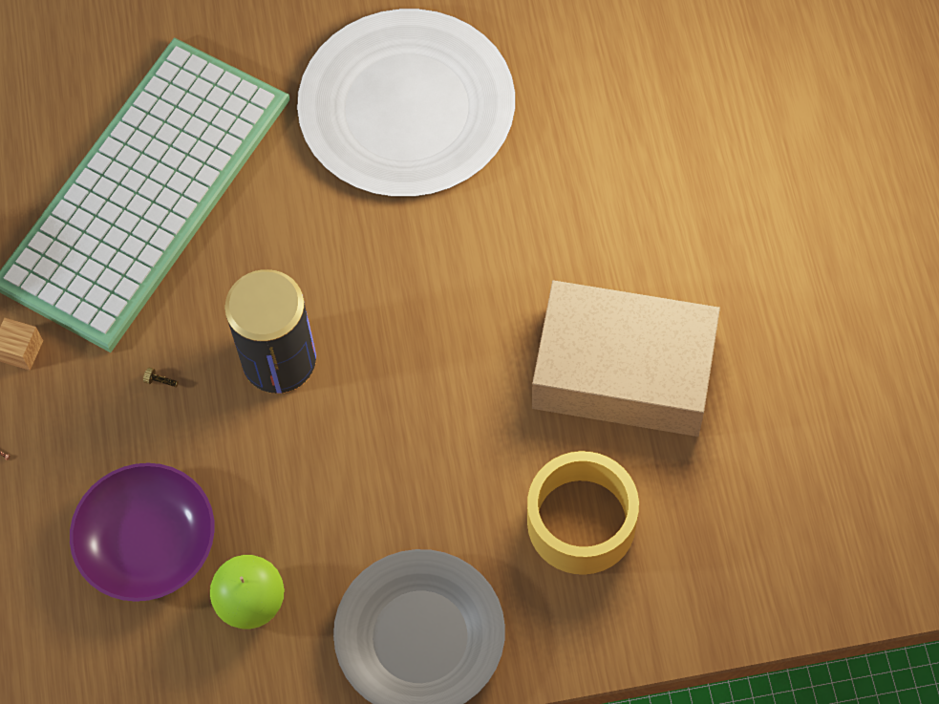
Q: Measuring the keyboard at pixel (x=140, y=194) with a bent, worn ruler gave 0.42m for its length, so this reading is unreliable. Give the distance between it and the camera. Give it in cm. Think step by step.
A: Real span: about 30.1 cm
Endpoints: (49, 319), (229, 65)
Span in the image = sqrt((229 - 49)^2 + (319 - 65)^2) = 311 px
Focal length: about 2010 px
Depth = focal length * real span / span in the image = 2010 * 30.1 / 311 = 194.5 cm
